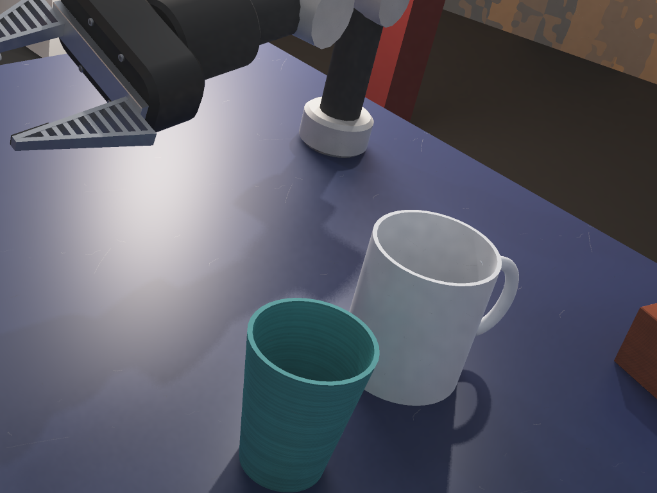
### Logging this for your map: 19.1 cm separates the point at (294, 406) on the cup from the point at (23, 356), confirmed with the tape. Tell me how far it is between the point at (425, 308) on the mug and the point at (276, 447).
12.9 cm

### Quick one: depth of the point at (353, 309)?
63.2 cm

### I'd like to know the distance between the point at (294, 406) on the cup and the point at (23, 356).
19.1 cm

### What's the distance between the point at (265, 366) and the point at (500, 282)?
33.4 cm

